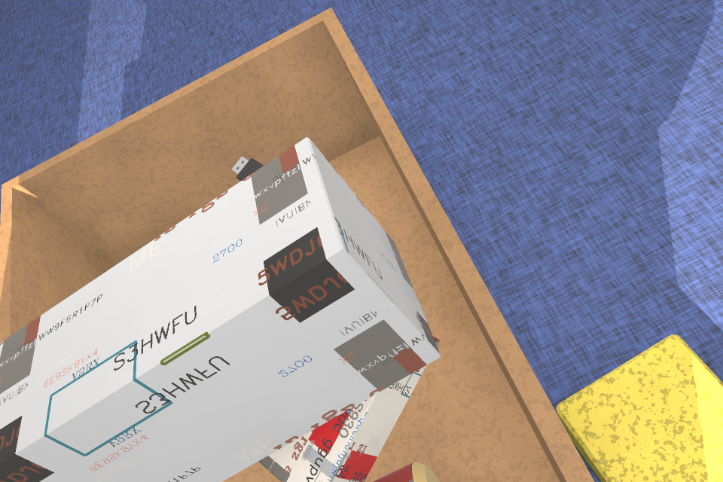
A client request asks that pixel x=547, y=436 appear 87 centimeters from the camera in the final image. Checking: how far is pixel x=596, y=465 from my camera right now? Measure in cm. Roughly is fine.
34 centimeters

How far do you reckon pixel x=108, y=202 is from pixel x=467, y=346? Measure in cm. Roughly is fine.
28 centimeters

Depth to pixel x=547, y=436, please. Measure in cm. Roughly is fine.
26 centimeters

